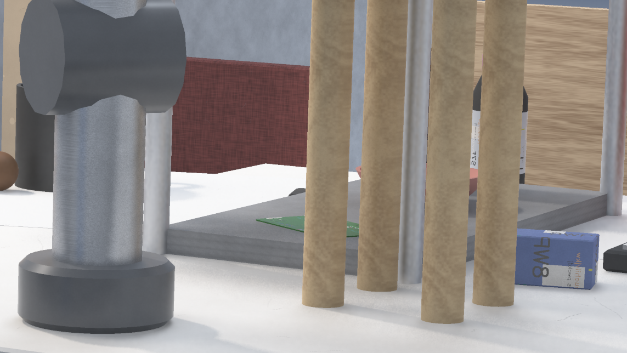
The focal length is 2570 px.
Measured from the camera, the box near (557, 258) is 5 ft away.
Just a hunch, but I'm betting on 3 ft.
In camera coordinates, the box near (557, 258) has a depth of 5 ft.
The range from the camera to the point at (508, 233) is 5 ft.
